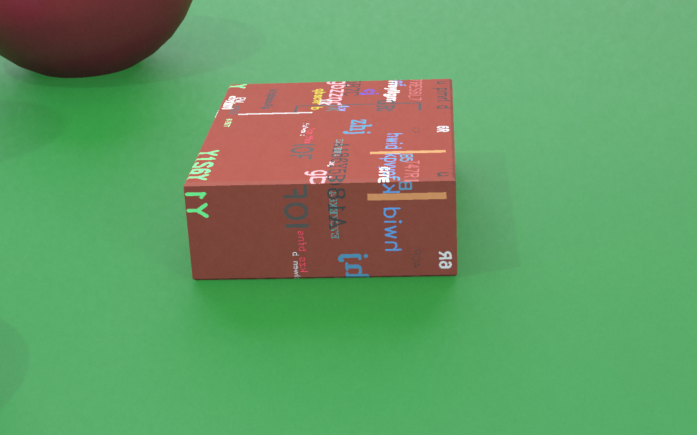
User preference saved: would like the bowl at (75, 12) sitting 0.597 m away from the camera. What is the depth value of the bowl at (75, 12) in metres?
0.515 m
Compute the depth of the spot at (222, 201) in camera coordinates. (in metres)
0.36 m
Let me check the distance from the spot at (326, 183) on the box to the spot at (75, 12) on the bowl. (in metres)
0.197 m
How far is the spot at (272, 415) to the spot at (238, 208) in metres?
0.074 m
